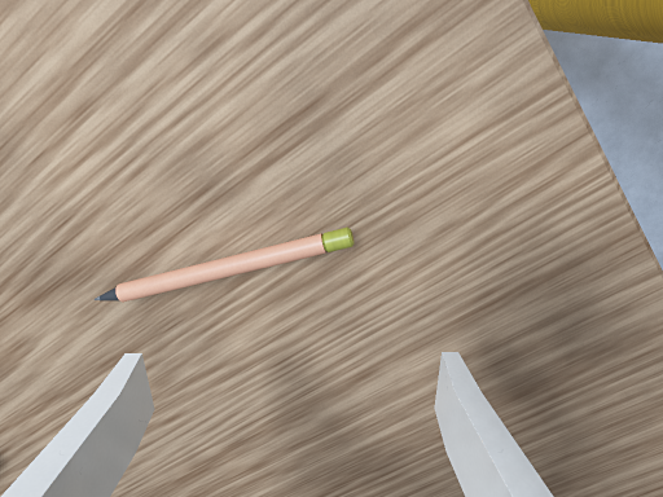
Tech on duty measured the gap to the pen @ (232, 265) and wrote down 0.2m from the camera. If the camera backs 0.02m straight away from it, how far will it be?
0.22m.
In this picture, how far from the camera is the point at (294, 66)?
0.171m.
